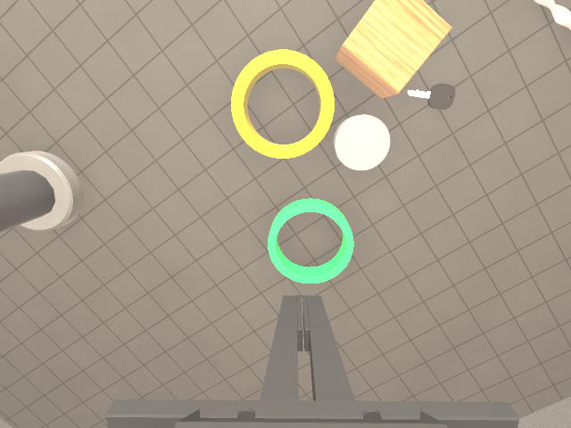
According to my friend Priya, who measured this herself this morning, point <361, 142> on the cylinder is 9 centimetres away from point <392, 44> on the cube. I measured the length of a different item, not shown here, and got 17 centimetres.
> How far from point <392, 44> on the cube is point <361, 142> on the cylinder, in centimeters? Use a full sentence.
Going straight from point <361, 142> on the cylinder to point <392, 44> on the cube covers 9 centimetres.
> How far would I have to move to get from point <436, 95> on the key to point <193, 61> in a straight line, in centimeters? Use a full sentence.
The direct distance between point <436, 95> on the key and point <193, 61> works out to 24.8 centimetres.
